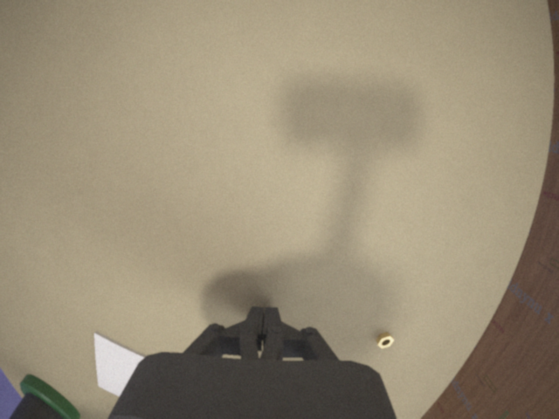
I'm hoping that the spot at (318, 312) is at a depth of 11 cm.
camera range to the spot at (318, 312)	14.1 cm.
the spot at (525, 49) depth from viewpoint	9.7 cm.
